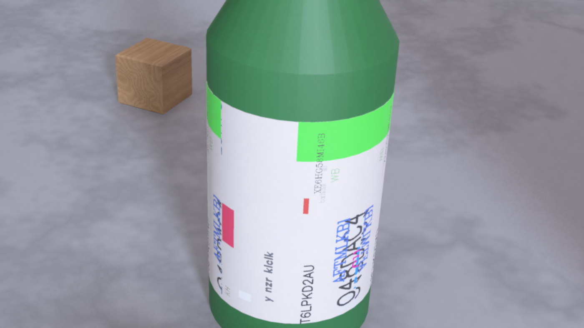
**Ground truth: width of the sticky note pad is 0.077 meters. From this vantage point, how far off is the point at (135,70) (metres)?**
0.461 meters

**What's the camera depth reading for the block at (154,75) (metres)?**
0.457 meters

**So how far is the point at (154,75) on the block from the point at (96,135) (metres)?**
0.047 meters

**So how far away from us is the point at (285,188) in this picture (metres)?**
0.265 meters

